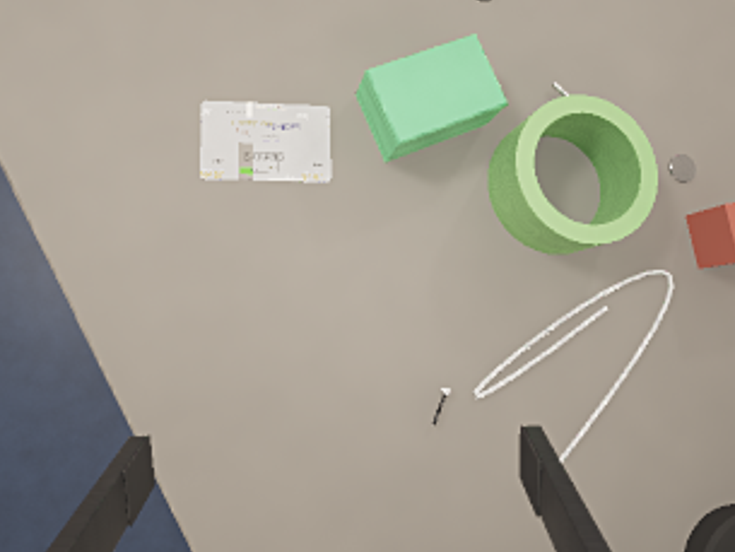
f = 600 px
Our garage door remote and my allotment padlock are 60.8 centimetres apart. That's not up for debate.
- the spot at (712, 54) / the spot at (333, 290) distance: 36.3 centimetres
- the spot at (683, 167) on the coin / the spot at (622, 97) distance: 7 centimetres
